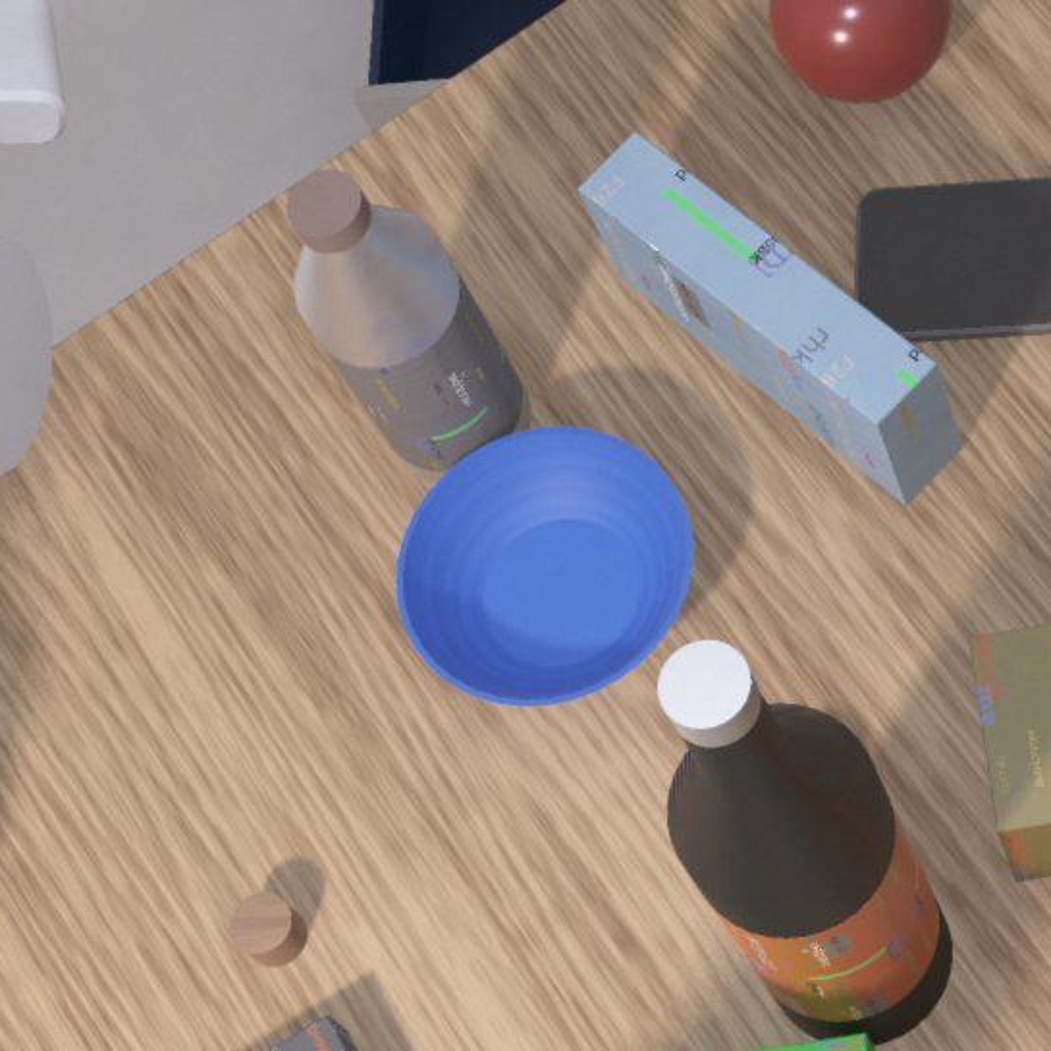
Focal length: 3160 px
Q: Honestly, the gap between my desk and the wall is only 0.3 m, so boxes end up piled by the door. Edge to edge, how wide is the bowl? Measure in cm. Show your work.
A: Distance ~ 132.8 cm
Edge pixels: (398, 565), (691, 565)
Apparent size = 691 - 398 = 293 px
Real size = distance * apparent size / focal length = 132.8 * 293 / 3160 = 12.3 cm
